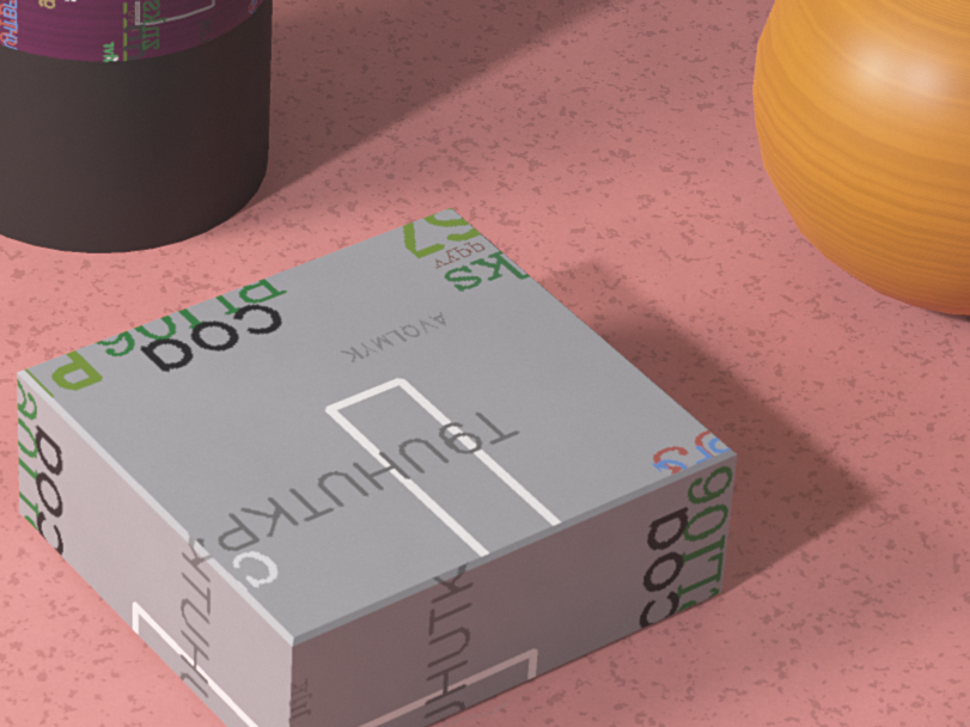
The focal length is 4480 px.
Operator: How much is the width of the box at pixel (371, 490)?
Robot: 91 millimetres.
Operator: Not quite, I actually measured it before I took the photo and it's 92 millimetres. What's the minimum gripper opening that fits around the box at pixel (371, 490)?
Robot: 92 millimetres.
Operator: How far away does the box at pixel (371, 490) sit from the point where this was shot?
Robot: 692 millimetres.
